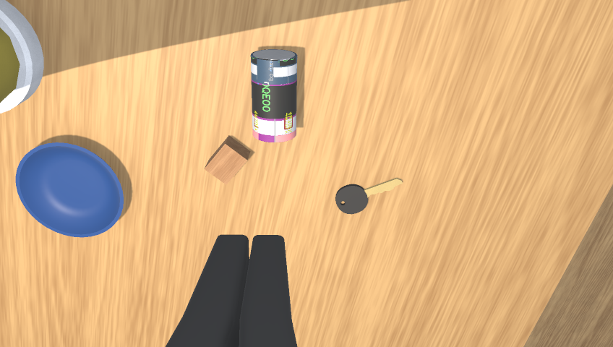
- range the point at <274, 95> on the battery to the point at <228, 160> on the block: 0.072 metres
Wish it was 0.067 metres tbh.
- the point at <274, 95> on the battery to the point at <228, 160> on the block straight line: 0.072 metres
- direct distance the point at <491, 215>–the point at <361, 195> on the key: 0.112 metres
